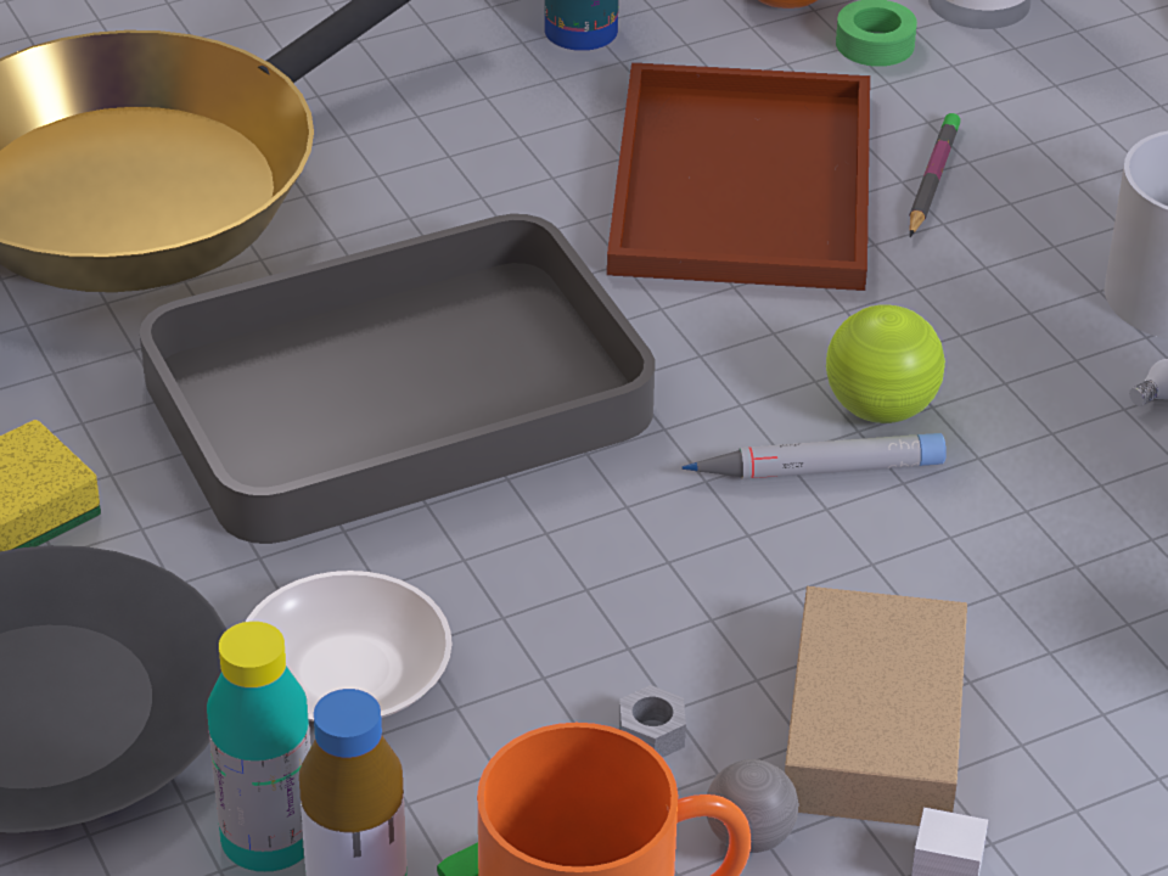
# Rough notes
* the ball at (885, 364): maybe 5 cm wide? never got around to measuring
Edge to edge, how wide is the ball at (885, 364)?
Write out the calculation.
Distance from the camera ≈ 163.3 cm
Edge pixels: (843, 405), (926, 322)
Size in the image = √((926 − 843)² + (405 − 322)²) = 117 px
Focal length ≈ 2930 px
True size = distance from the camera × size in the image ÷ focal length = 163.3 × 117 ÷ 2930 = 6.5 cm
